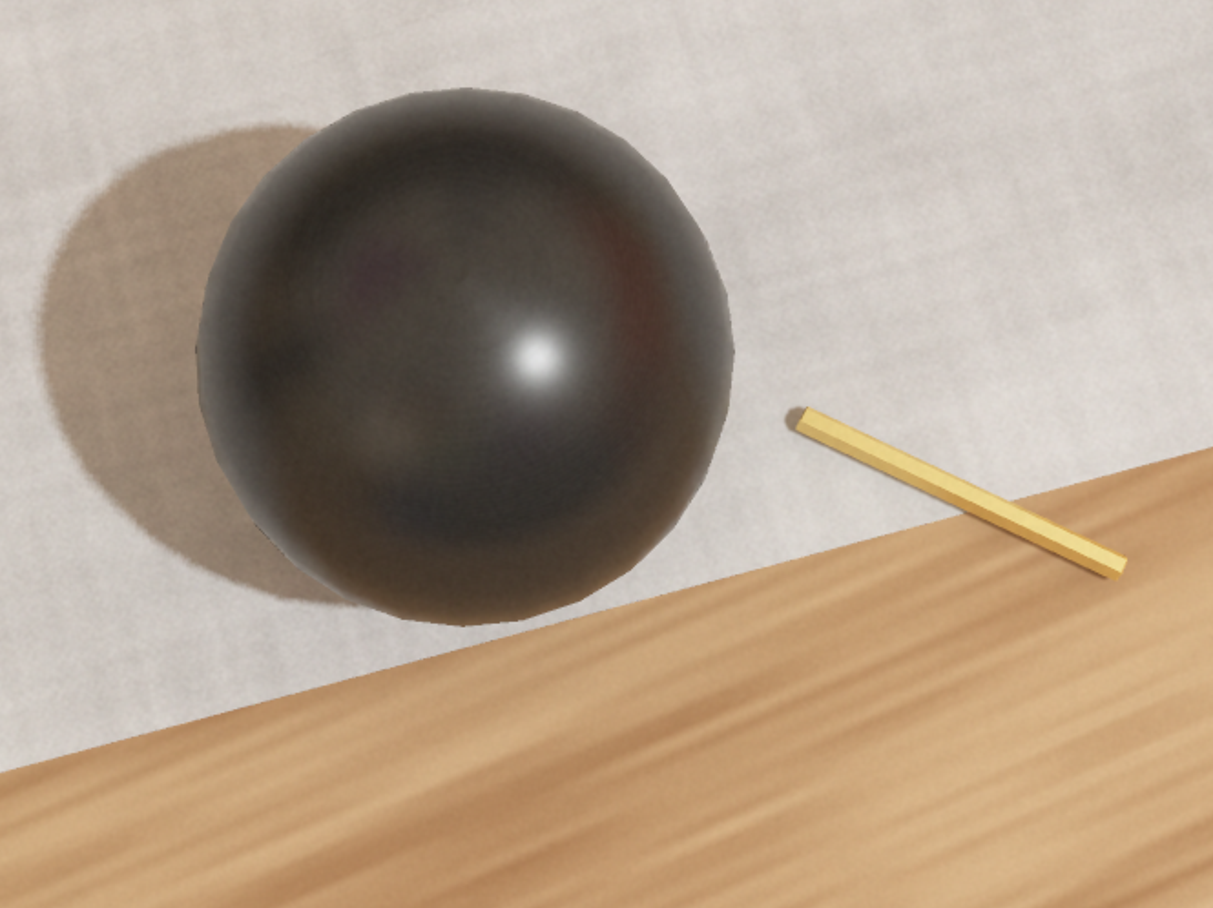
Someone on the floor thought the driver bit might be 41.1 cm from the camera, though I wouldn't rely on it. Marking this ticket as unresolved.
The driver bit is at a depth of 29.7 cm.
